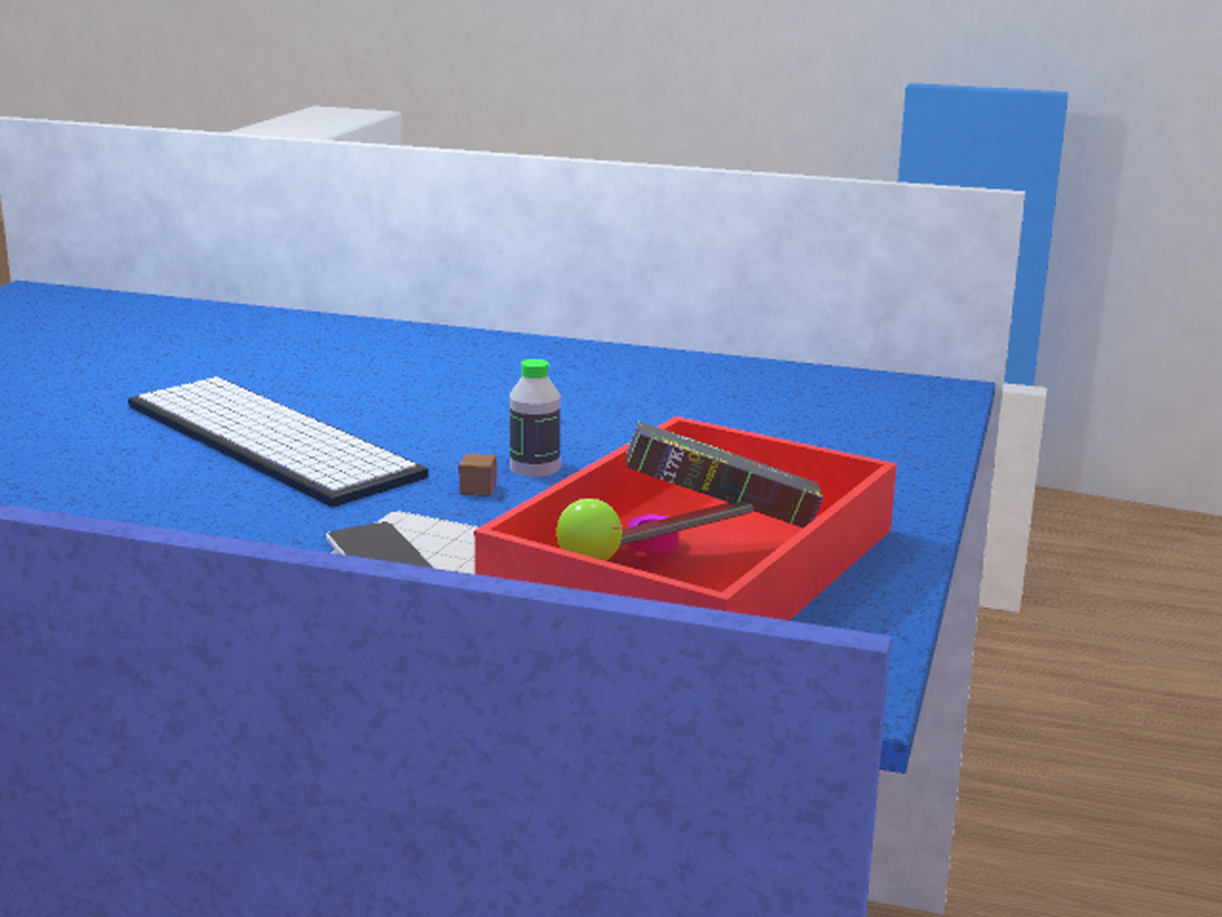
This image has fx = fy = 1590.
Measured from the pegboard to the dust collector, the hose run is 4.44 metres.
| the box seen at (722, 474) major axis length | 0.2 metres. |
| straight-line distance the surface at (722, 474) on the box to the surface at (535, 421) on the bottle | 0.28 metres. |
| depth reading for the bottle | 1.76 metres. |
